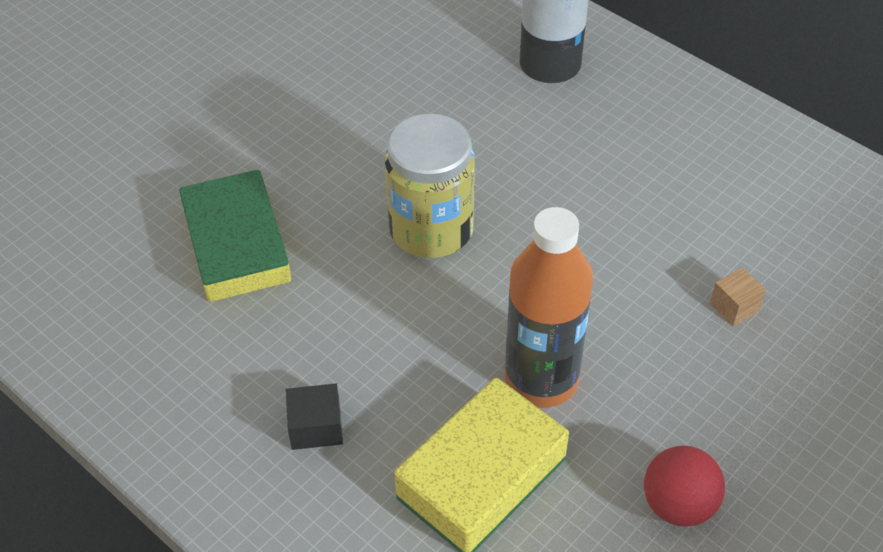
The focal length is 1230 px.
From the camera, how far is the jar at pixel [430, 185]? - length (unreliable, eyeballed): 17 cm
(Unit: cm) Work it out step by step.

Physical span ≈ 12.0 cm
Endpoints: (429, 114), (429, 257)
Apparent span = 257 − 114 = 143 px
Depth = focal length × physical span ÷ apparent span = 1230 × 12.0 ÷ 143 = 103.2 cm
